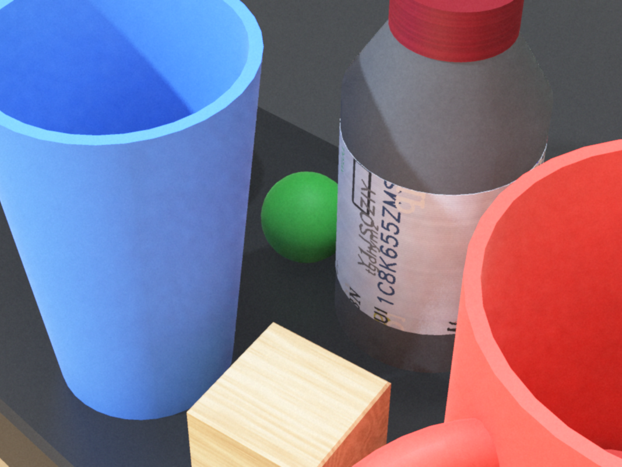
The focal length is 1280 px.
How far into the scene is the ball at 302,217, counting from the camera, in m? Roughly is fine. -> 0.35
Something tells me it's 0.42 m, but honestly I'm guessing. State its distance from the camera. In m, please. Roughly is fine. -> 0.35
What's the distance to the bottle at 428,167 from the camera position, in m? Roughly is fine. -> 0.29
